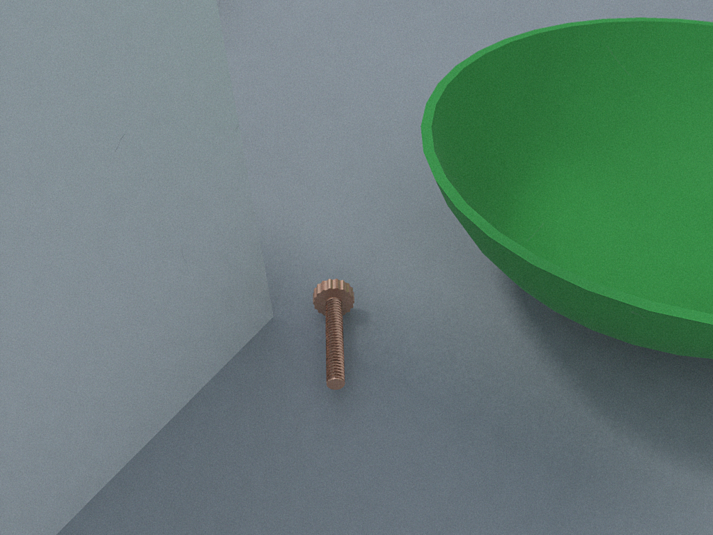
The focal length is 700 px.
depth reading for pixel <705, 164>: 9.5 inches.
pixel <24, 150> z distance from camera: 4.7 inches.
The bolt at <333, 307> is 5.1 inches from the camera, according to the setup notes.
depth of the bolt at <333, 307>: 5.1 inches.
